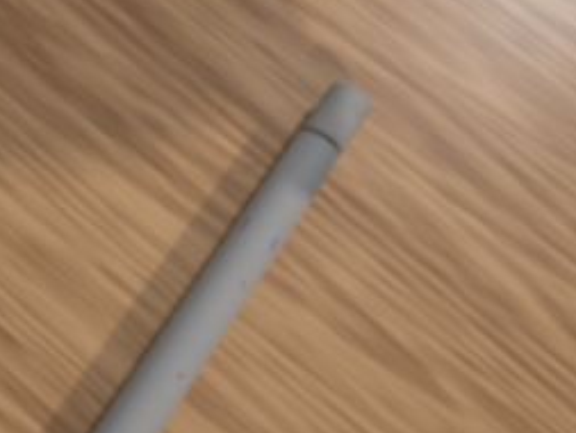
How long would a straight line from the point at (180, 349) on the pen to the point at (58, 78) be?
2.2 inches
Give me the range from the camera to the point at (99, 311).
5.7 inches
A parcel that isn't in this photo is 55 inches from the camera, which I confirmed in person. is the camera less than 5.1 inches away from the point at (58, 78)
no
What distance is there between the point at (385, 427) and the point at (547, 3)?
3.6 inches
